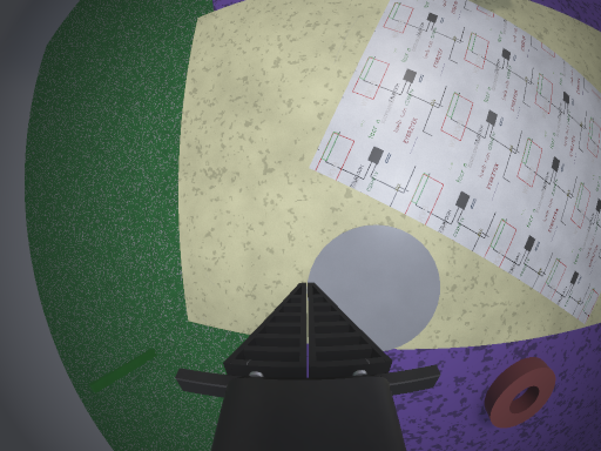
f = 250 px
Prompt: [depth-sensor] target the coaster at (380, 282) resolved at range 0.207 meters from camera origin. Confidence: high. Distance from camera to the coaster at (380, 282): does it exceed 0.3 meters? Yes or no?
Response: no

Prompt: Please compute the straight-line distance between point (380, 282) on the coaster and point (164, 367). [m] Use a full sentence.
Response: Between point (380, 282) on the coaster and point (164, 367), the distance is 2.271 meters.

